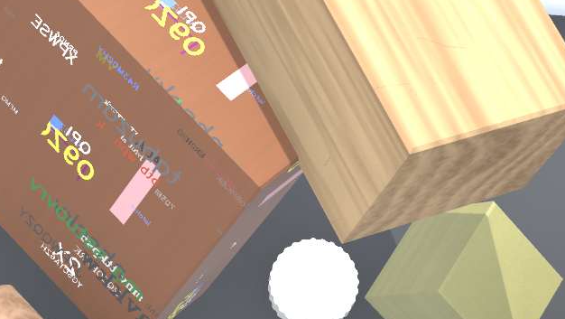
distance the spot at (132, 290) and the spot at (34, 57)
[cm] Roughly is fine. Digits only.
8

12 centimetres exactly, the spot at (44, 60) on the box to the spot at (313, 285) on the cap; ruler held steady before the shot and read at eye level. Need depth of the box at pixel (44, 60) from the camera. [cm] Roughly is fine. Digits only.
68

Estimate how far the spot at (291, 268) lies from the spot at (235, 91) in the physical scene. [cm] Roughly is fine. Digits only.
9

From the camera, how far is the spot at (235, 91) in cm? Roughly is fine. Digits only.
67

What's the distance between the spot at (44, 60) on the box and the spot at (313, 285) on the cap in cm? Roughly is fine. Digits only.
12

